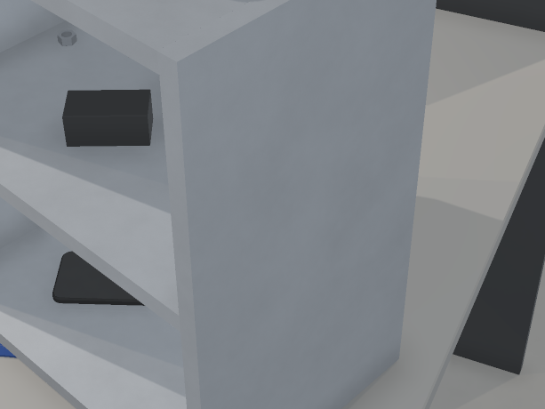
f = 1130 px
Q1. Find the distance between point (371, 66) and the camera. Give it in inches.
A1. Maybe 32.9 inches.

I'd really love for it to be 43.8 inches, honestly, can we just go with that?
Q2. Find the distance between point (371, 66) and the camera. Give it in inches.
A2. Maybe 32.9 inches.

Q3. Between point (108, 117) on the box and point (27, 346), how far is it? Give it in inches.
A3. Estimated: 11.1 inches.

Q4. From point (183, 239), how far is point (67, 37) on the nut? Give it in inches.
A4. Around 16 inches.

